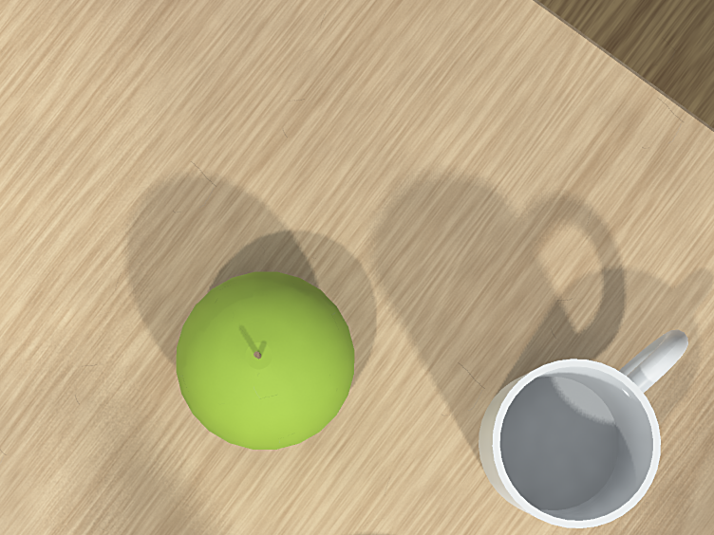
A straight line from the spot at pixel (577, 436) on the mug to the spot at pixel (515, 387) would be 100 mm long.
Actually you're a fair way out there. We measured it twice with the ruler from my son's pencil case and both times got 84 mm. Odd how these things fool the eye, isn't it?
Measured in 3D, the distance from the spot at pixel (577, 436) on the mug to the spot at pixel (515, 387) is 84 mm.
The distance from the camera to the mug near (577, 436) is 577 mm.
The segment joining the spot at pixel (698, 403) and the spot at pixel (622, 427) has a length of 38 mm.
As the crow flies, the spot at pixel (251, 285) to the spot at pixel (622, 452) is 156 mm.
